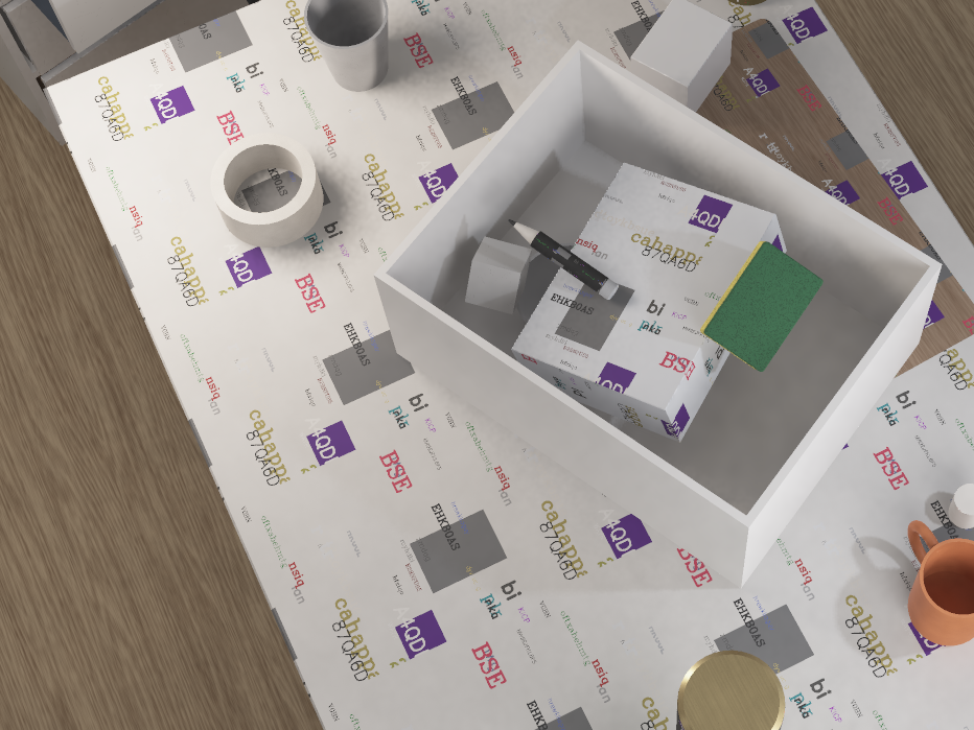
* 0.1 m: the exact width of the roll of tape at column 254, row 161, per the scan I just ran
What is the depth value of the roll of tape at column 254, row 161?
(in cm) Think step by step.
Actual size ≈ 10.0 cm (your figure)
Edge pixels: (218, 209), (316, 170)
Size in pixels = √((316 - 218)² + (209 - 170)²) = 105 px
Focal length ≈ 1960 px
Distance from the camera = focal length × actual size / size in pixels = 1960 × 10.0 / 105 = 186.7 cm
